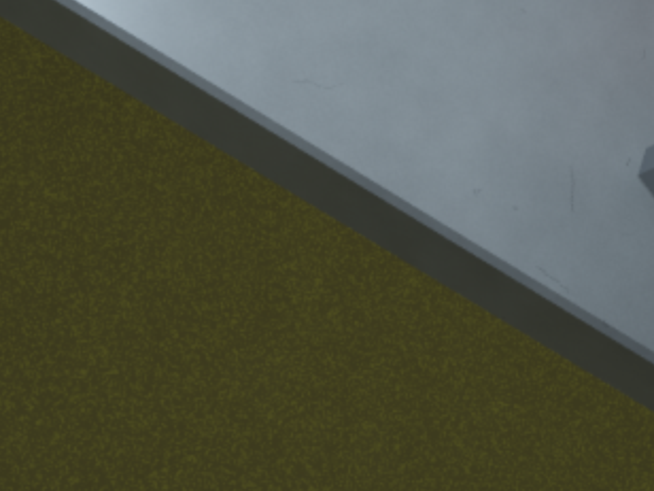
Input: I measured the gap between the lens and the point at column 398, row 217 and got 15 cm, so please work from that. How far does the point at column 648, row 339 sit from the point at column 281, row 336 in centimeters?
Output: 70.4 cm
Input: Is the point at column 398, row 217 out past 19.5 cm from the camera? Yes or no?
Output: No
